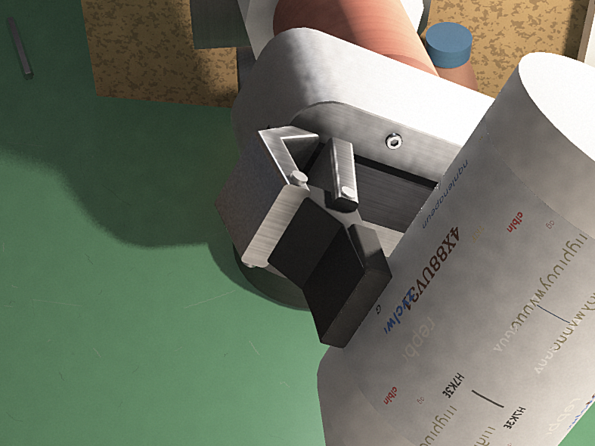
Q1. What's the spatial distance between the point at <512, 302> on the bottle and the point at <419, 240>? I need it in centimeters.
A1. Roughly 3 centimetres.

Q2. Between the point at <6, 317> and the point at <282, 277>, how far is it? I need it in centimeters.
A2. Roughly 18 centimetres.

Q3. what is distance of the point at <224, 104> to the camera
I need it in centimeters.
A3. Roughly 95 centimetres.

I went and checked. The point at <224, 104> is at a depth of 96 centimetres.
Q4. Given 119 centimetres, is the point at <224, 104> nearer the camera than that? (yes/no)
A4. Yes.

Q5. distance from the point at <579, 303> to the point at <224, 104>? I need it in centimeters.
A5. Roughly 69 centimetres.

